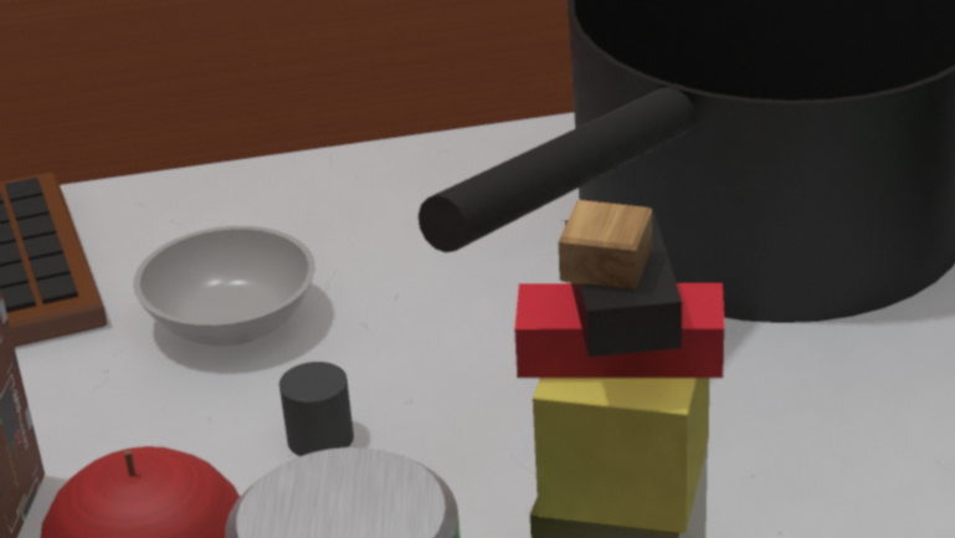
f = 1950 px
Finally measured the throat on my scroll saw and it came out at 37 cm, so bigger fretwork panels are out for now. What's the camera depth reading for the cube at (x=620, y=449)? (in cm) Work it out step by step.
True size ≈ 6.3 cm
Endpoints: (535, 455), (704, 455)
Apparent size = 704 - 535 = 169 px
Depth = focal length * true size / apparent size = 1950 * 6.3 / 169 = 72.7 cm
